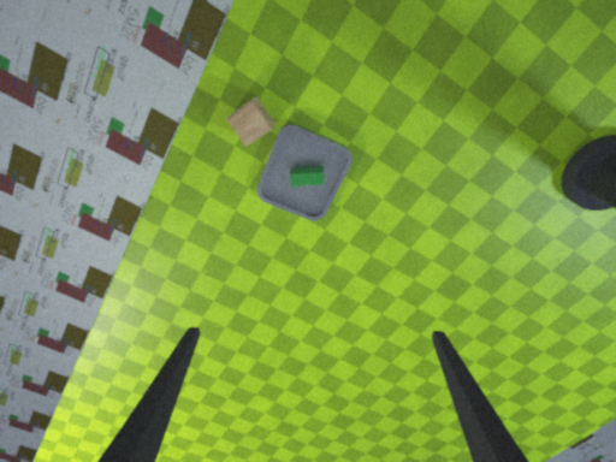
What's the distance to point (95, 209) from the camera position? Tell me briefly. About 141.8 centimetres from the camera.
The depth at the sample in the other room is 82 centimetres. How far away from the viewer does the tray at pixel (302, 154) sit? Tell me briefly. Close to 43.3 centimetres.
